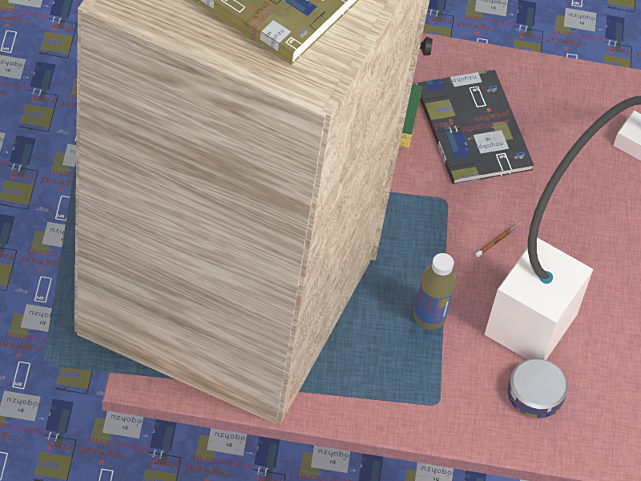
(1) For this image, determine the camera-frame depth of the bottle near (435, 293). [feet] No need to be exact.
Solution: roughly 11 feet
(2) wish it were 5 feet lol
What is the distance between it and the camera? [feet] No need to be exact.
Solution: roughly 11 feet
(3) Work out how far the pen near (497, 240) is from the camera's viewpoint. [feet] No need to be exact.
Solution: roughly 11 feet
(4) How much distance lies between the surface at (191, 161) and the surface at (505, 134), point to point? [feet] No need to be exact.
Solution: roughly 3 feet
